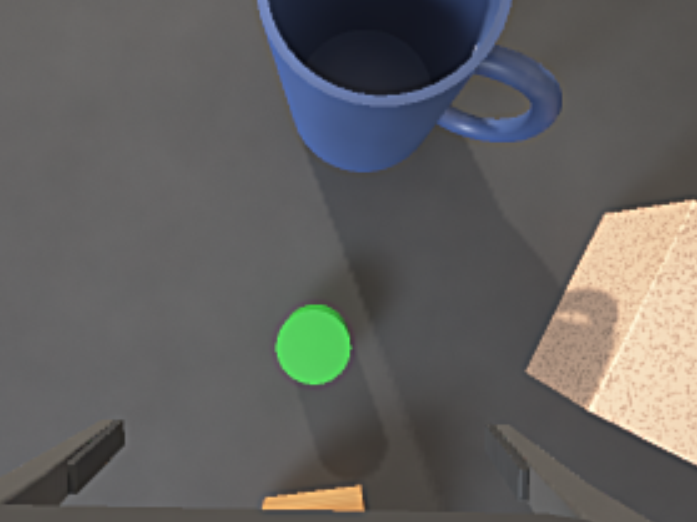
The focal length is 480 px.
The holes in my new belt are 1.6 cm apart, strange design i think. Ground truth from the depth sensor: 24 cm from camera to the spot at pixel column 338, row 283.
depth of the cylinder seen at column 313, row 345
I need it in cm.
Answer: 21.5 cm from the camera.
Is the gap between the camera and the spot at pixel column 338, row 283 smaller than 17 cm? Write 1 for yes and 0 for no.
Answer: 0
